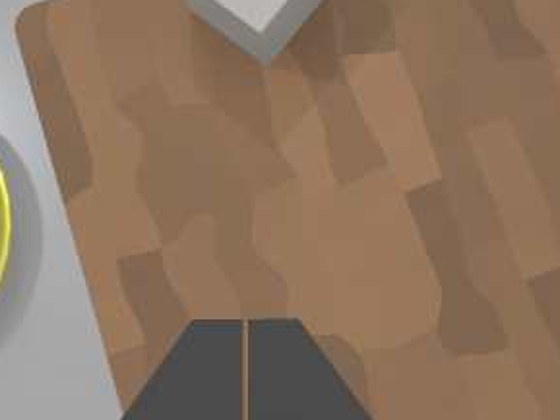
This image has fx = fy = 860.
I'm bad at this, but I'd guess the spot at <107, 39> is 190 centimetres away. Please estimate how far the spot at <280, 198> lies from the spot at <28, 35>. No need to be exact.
roughly 16 centimetres
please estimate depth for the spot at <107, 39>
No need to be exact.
I'd say 44 centimetres.
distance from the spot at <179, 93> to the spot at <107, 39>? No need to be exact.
roughly 5 centimetres
